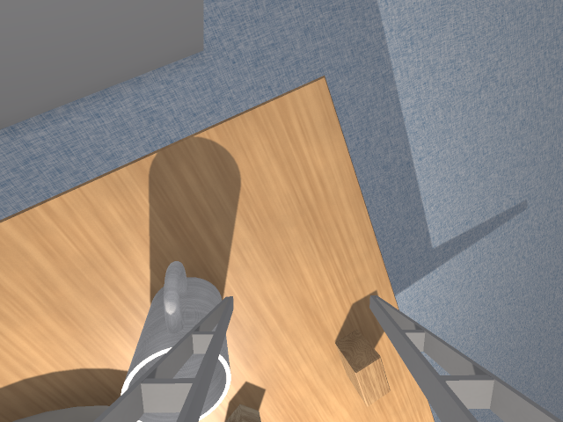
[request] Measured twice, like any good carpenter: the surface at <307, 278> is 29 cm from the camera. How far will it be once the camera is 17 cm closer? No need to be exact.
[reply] 12 cm
